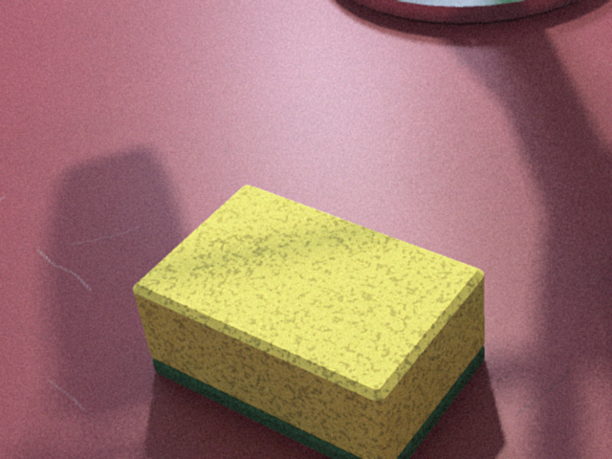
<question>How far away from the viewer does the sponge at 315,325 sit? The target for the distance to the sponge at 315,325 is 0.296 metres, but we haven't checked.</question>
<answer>0.329 metres.</answer>
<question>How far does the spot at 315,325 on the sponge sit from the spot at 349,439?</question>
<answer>0.033 metres.</answer>
